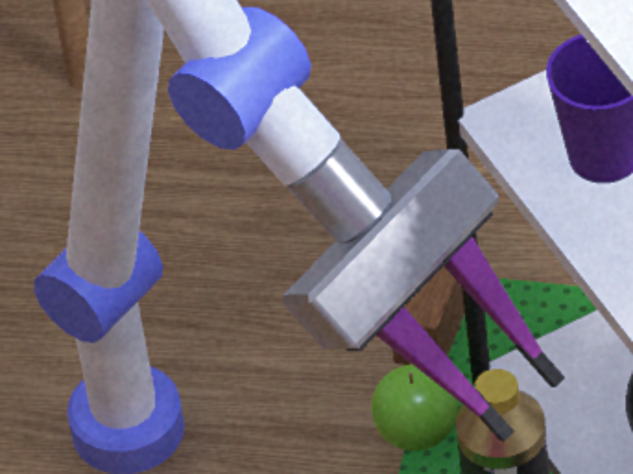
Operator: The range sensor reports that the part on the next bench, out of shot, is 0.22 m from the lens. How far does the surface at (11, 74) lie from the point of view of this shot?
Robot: The camera is 4.69 m from the surface at (11, 74).
